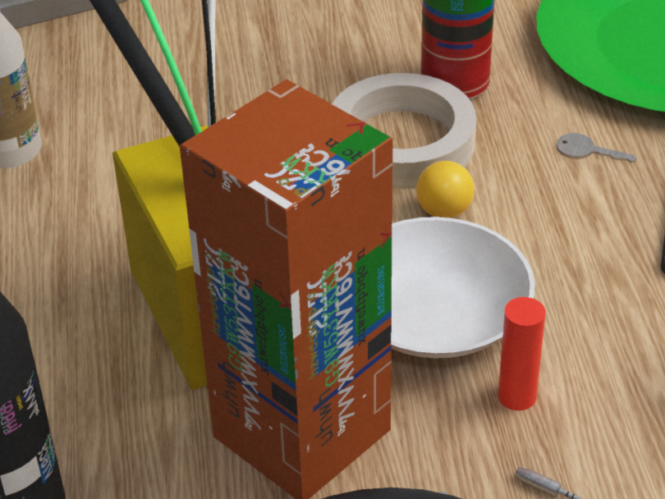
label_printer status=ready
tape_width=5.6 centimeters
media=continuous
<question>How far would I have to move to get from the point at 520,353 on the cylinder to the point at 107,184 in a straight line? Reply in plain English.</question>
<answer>Estimated: 35.3 centimeters.</answer>
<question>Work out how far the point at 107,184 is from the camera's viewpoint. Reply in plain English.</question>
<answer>Close to 106.1 centimeters.</answer>
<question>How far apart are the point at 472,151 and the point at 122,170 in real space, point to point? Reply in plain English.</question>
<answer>Approximately 28.3 centimeters.</answer>
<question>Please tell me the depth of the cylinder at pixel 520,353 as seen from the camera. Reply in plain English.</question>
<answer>Roughly 86.1 centimeters.</answer>
